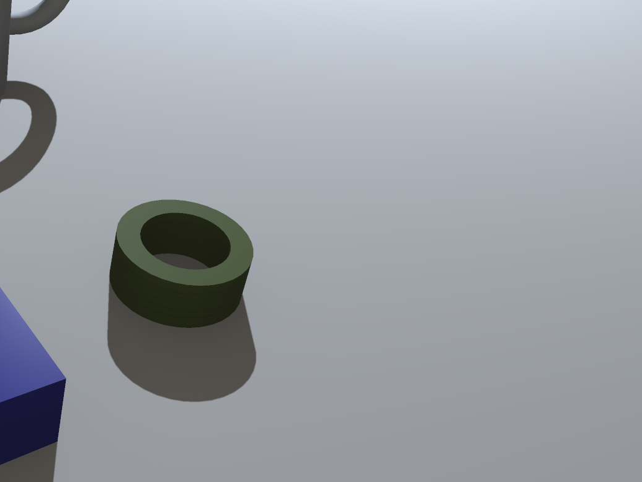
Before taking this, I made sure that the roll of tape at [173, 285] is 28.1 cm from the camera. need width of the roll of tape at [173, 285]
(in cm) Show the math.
Depth = 28.1 cm (your figure)
Edges: (114, 245), (245, 282)
Size in the image = √((245 - 114)² + (282 - 245)²) = 136 px
Focal length ≈ 830 px
Actual size = depth · size in the image / focal length = 28.1 · 136 / 830 = 4.6 cm
